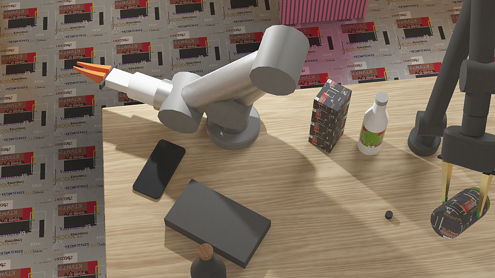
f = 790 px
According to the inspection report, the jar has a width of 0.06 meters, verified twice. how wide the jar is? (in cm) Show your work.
True span ≈ 6.0 cm, as given
No estimate is needed, so the answer is 6.0 cm.
